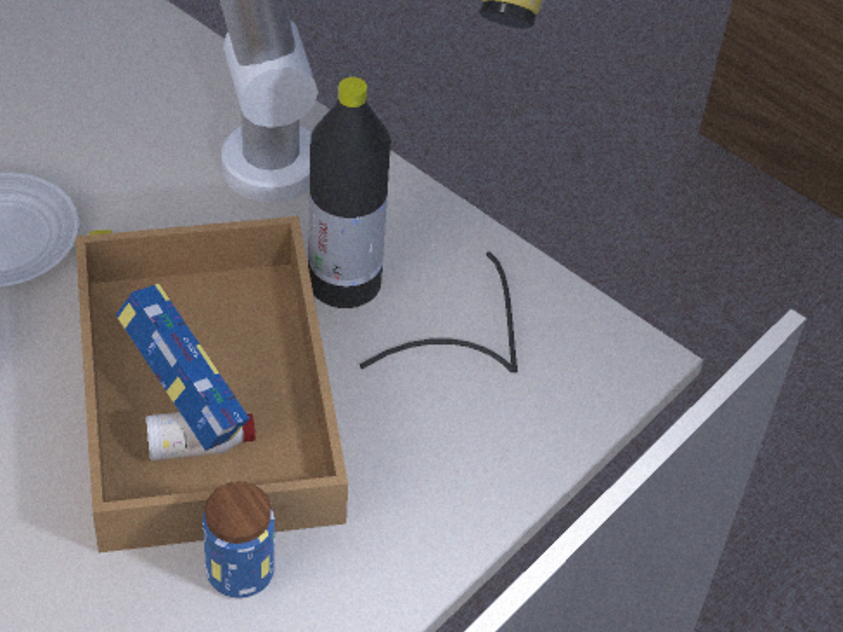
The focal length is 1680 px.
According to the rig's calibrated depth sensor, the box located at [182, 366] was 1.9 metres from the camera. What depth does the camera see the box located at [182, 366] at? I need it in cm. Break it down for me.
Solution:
Distance from the camera = 190.0 cm (as stated)
Answer: 190.0 cm
